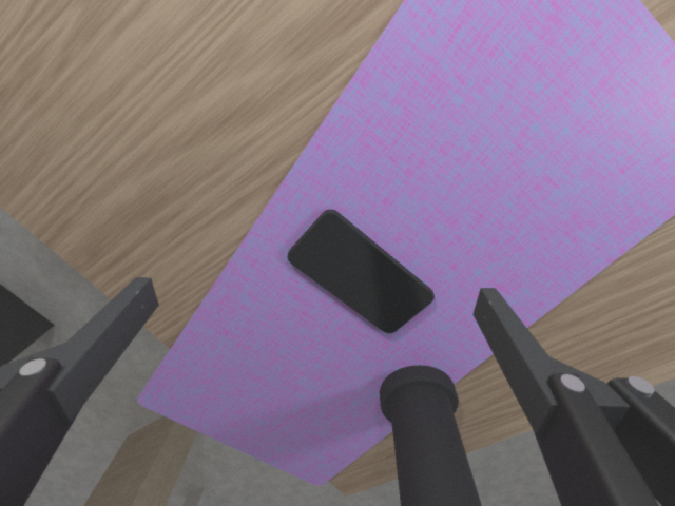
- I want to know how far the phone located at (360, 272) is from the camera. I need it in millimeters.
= 326
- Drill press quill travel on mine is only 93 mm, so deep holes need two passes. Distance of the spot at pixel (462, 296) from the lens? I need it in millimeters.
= 343
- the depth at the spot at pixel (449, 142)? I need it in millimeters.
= 276
